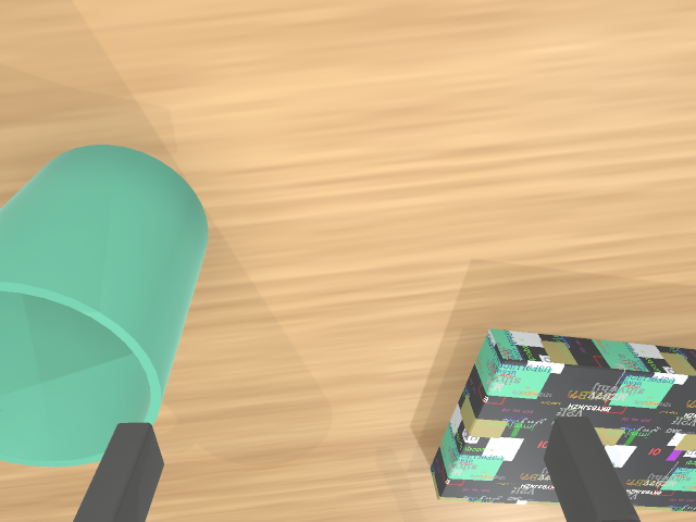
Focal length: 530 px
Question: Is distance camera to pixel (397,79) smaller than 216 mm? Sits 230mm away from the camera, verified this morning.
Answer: no

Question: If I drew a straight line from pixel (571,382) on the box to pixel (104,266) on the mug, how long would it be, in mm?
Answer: 257 mm

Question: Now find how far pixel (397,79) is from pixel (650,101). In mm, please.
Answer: 119 mm

